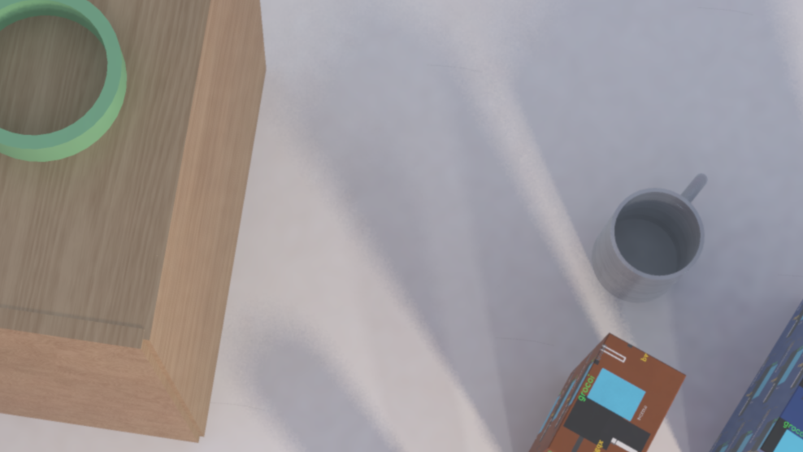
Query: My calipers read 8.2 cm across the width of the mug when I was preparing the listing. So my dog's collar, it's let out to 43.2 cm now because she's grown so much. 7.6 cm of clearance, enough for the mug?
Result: nope
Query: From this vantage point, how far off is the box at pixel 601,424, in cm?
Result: 126.1
